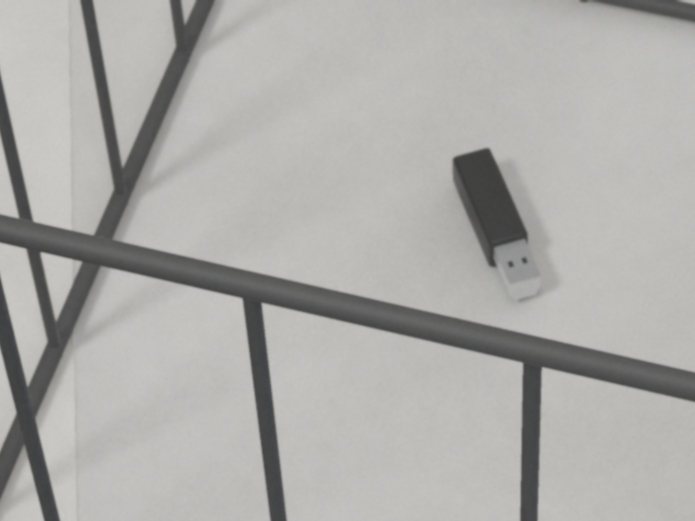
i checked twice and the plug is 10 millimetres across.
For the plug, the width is 10 millimetres.
